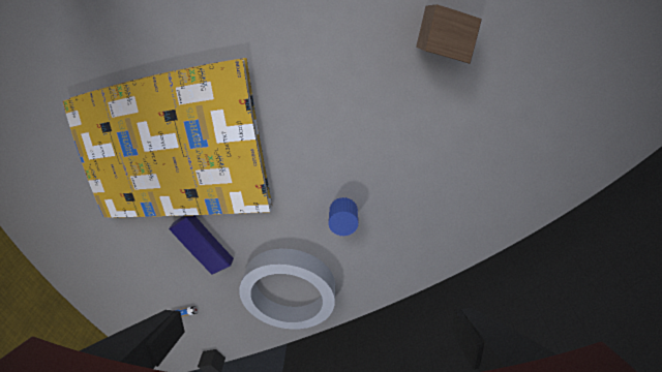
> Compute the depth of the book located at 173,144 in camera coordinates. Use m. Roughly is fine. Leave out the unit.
0.27
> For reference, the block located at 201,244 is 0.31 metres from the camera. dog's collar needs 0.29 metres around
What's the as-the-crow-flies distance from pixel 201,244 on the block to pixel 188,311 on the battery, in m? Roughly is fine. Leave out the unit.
0.12
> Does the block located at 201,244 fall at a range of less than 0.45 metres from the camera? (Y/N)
Y
